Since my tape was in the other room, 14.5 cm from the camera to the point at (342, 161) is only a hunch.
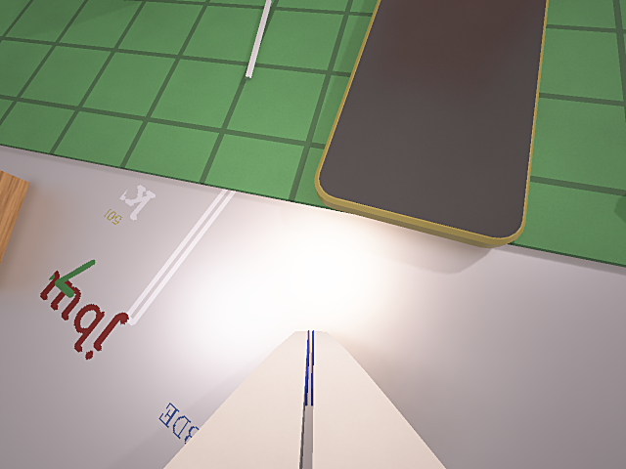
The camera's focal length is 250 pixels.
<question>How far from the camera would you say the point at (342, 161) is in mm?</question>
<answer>approx. 98 mm</answer>
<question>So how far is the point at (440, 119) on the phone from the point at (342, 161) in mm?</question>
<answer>approx. 43 mm</answer>
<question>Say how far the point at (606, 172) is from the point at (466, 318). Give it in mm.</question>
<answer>approx. 79 mm</answer>
